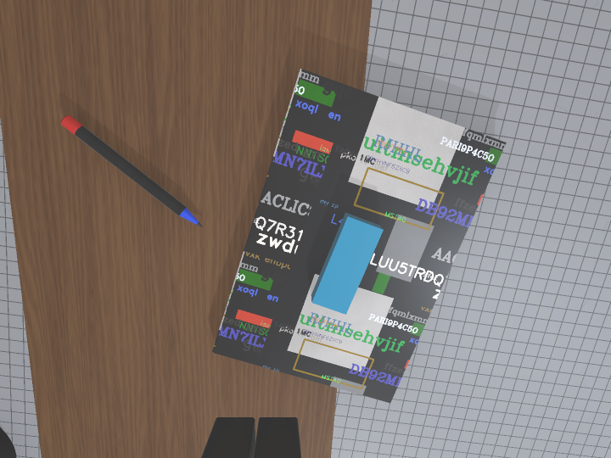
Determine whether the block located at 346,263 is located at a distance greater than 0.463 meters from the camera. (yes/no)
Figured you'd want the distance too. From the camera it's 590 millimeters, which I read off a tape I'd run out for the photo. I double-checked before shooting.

yes

